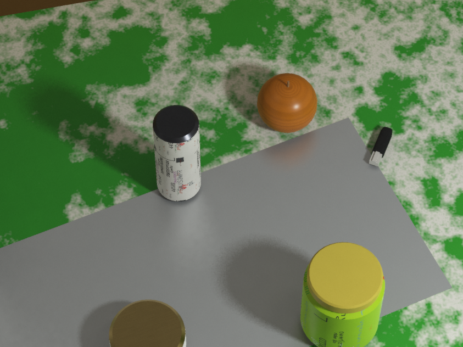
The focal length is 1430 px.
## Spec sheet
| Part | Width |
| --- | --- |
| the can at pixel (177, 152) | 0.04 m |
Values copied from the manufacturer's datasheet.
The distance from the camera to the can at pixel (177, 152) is 1.25 m.
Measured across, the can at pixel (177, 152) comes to 0.04 m.
